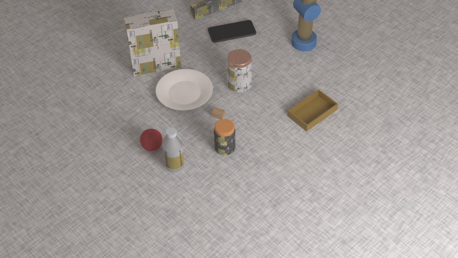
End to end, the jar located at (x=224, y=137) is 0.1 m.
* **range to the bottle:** 1.88 m
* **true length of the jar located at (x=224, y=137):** 0.1 m
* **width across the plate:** 0.16 m
